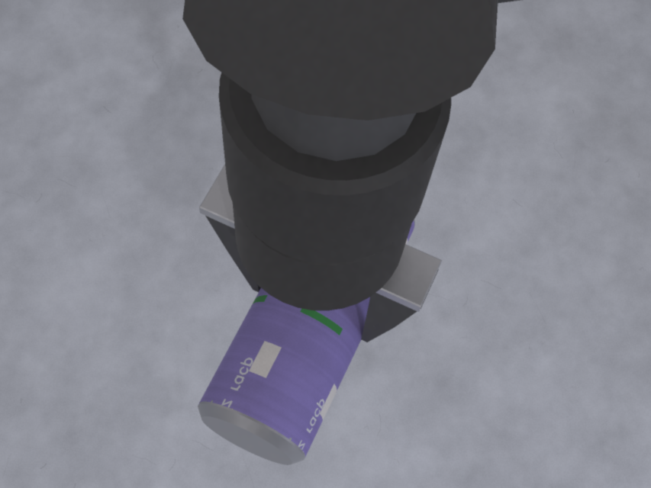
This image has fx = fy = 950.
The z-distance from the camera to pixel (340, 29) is 190 mm.
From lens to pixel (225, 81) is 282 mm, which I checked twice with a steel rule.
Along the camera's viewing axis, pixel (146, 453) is 760 mm out.
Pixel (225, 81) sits 282 mm from the camera.
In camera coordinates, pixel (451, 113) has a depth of 890 mm.
